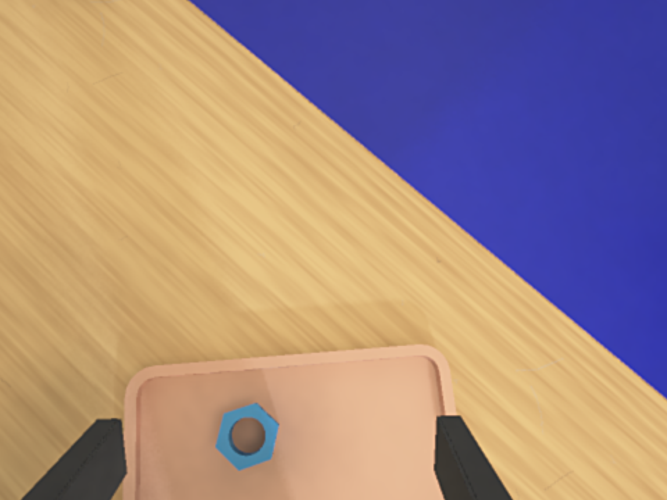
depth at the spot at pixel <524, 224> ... 1252 mm
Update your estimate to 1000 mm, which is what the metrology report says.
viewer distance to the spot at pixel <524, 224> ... 1000 mm
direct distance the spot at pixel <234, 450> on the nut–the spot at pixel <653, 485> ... 165 mm
